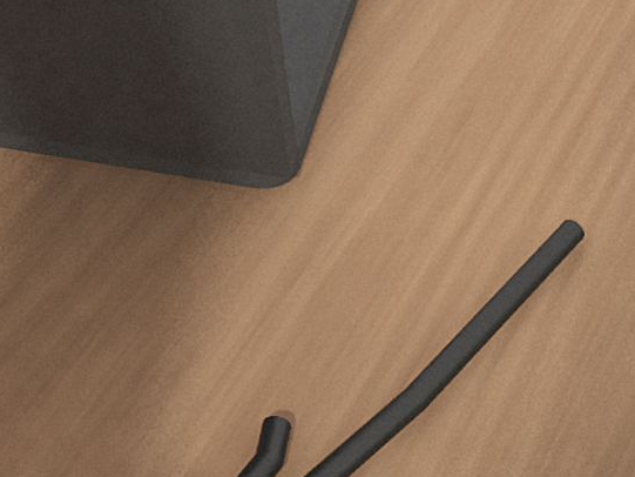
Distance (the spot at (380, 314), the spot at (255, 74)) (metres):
0.064
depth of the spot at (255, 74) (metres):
0.341
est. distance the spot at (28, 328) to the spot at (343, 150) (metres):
0.094
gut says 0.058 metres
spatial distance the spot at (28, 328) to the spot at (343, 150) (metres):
0.094
